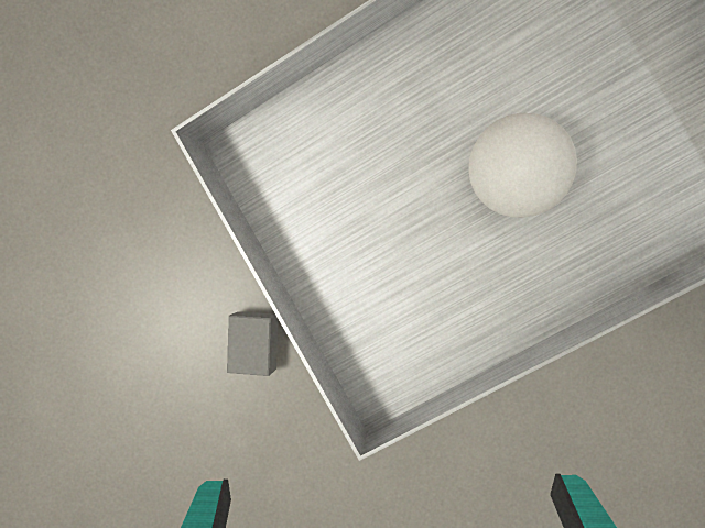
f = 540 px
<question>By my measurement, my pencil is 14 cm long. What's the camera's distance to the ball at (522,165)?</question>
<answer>Approximately 26.8 cm.</answer>
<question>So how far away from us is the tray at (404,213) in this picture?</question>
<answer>It's roughly 33.3 cm from the lens.</answer>
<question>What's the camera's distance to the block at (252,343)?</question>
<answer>I'd say 33.5 cm.</answer>
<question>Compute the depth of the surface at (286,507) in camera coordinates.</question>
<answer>Estimated at 35.7 cm.</answer>
